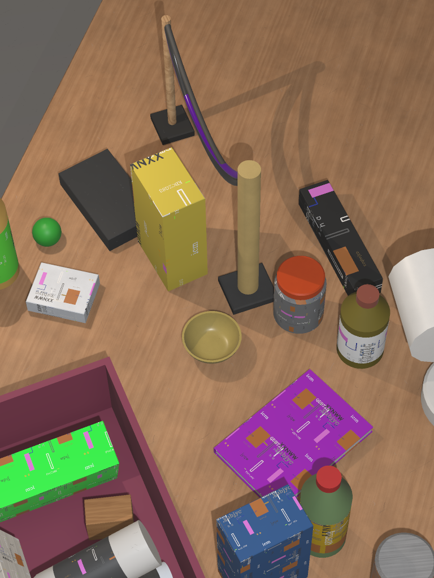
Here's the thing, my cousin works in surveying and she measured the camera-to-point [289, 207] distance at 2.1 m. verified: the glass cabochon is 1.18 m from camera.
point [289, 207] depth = 2.1 m.
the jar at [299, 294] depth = 1.9 m.
